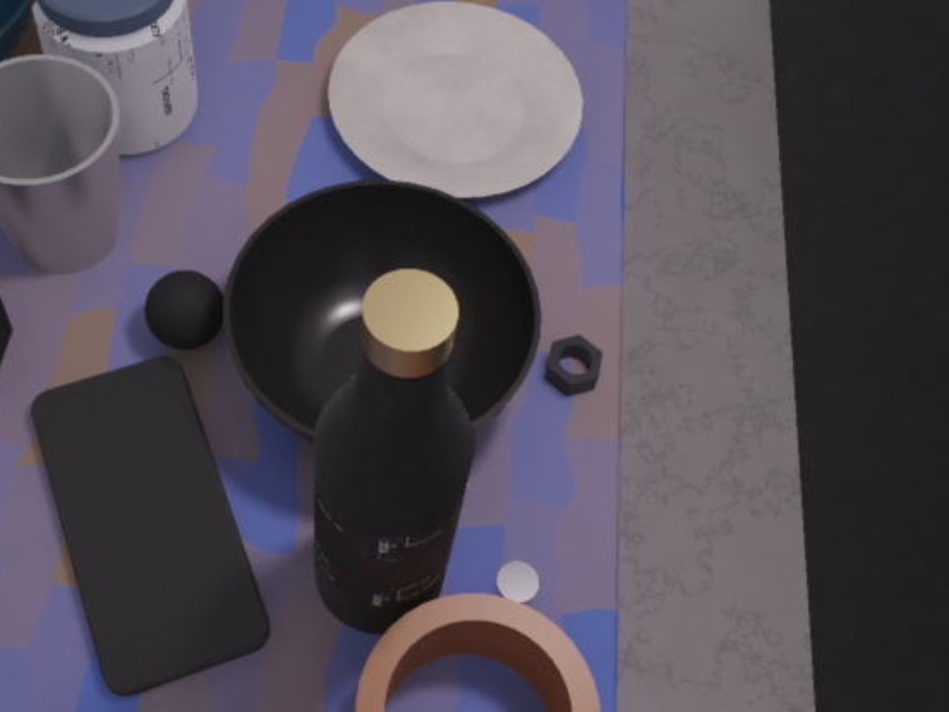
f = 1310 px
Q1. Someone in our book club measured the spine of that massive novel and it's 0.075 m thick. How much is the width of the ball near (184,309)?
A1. approx. 0.037 m

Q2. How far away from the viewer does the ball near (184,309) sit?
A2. approx. 0.631 m

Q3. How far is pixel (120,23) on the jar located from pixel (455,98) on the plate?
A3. approx. 0.204 m

